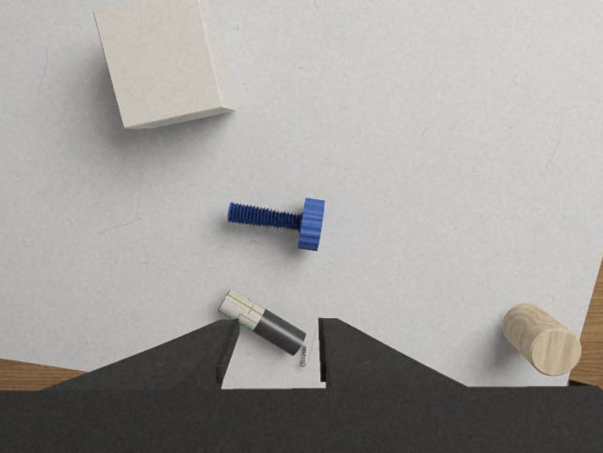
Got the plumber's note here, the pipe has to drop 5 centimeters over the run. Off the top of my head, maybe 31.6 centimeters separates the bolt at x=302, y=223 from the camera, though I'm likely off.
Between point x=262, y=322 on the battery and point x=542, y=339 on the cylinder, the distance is 20.1 centimeters.
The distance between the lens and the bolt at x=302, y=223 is 35.3 centimeters.
